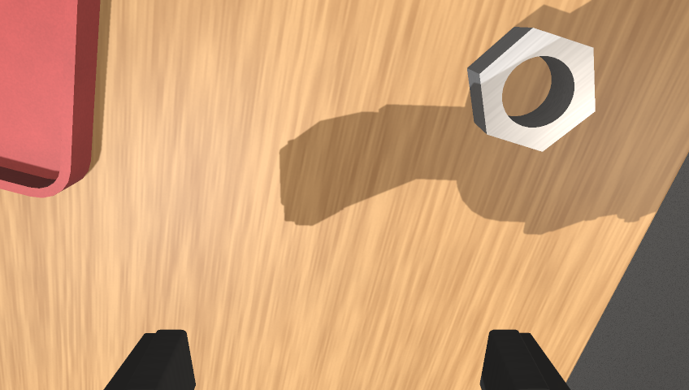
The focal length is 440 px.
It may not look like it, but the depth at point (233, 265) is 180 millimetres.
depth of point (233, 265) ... 180 millimetres
